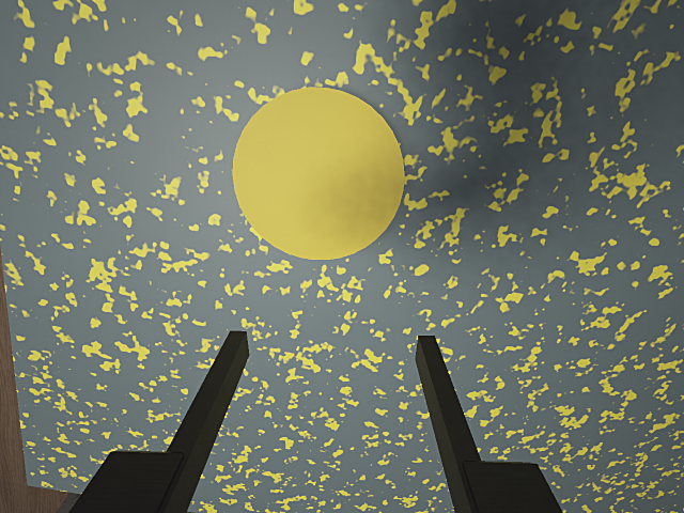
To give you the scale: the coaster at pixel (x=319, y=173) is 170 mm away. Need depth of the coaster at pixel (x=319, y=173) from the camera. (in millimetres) 170
